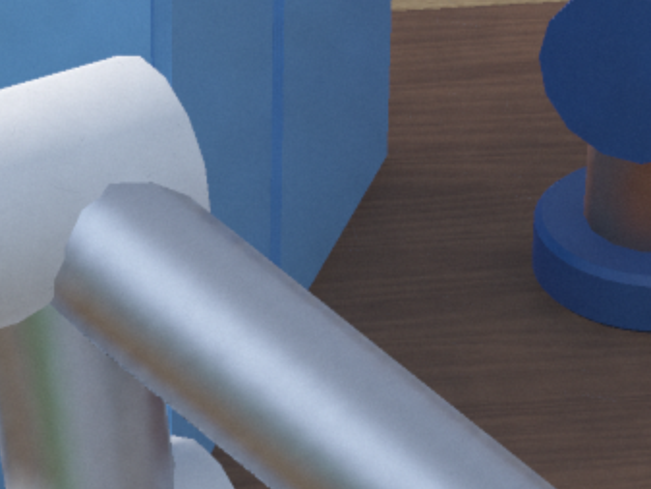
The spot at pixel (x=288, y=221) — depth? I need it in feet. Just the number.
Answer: 7.4
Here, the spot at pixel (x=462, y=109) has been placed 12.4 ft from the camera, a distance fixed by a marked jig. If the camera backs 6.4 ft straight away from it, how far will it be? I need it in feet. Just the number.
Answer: 18.8
